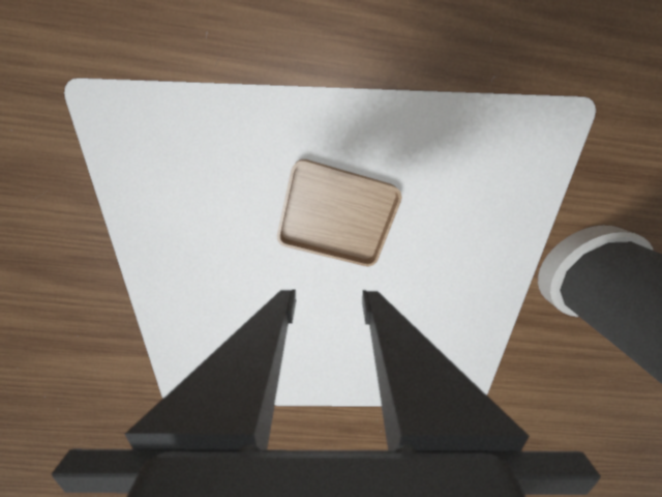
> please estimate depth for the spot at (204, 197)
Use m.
0.241 meters
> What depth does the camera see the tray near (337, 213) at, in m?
0.245 meters
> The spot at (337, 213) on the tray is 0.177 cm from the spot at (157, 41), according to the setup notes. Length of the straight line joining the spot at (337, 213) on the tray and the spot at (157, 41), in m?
That 0.177 cm doesn't fit this picture. I'd estimate 0.177 meters.
